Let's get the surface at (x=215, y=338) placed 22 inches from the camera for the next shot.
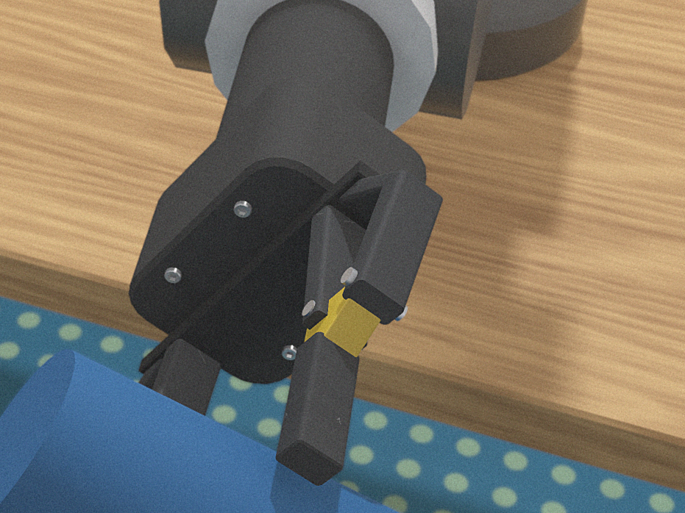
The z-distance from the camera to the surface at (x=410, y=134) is 27 inches.
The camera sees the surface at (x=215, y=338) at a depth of 17 inches.
